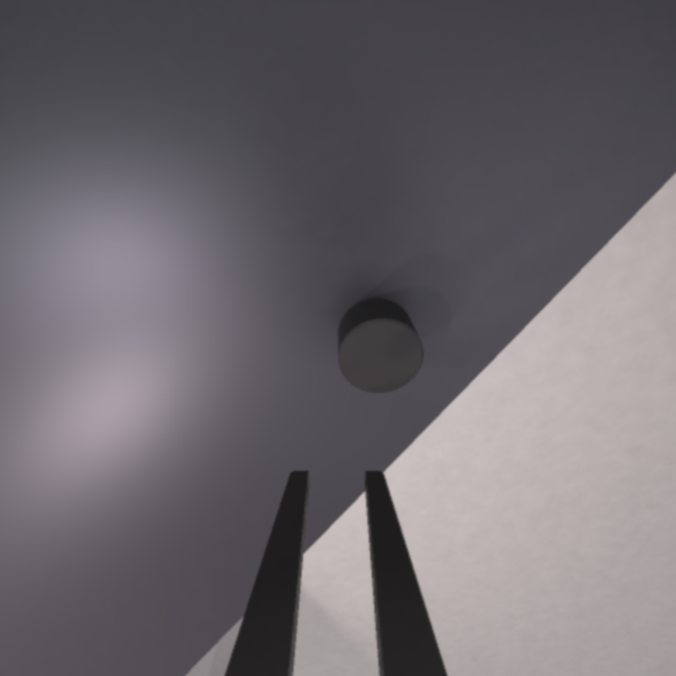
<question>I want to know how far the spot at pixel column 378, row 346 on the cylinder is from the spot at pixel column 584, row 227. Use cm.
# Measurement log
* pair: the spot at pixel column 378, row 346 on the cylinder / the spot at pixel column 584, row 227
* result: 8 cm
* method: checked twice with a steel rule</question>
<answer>The answer is 8 cm.</answer>
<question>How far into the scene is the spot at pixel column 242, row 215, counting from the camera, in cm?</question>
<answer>Depth: 11.6 cm.</answer>
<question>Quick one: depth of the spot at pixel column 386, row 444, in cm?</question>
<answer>16 cm from the camera.</answer>
